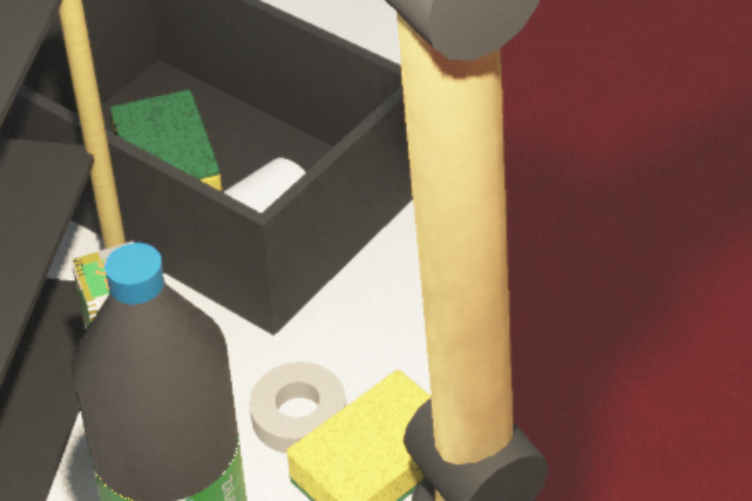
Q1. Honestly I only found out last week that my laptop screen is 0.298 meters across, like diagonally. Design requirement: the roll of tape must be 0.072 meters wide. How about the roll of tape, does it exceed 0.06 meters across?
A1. Yes.

